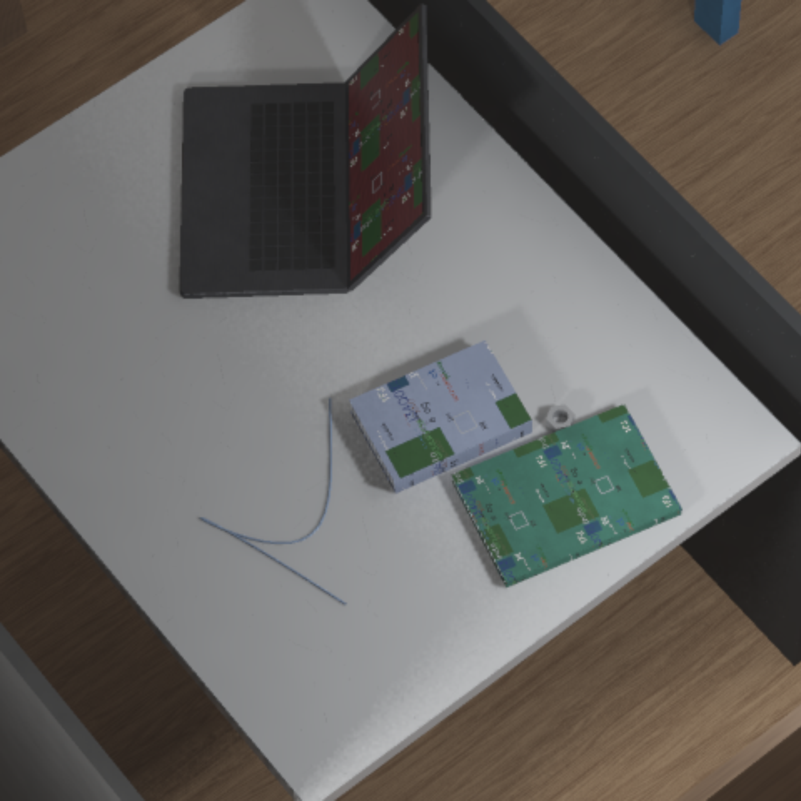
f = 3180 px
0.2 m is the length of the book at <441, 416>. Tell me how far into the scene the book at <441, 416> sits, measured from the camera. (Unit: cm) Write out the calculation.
Actual size ~ 20.0 cm (given)
Endpoints: (370, 447), (510, 384)
Size in the image = sqrt((510 - 370)**2 + (447 - 384)**2) = 154 px
Depth = focal length * actual size / size in the image = 3180 * 20.0 / 154 = 413.0 cm
